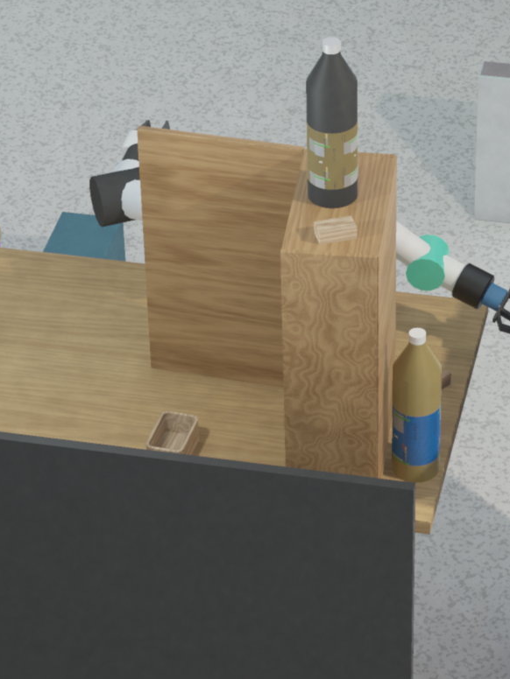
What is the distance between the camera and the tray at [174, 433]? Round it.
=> I'd say 5.3 metres.
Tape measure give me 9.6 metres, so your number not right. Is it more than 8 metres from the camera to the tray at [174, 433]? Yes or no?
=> Yes.
